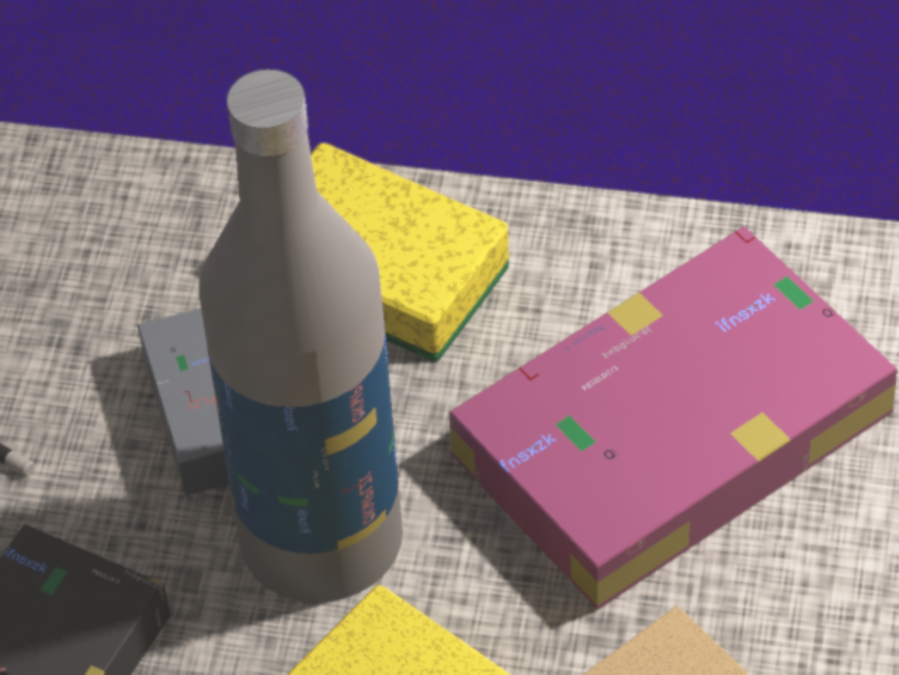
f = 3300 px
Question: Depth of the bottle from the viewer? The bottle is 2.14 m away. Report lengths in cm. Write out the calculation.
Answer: Distance from the camera ≈ 214.0 cm (as stated)
There's nothing to calculate: the depth is 214.0 cm.
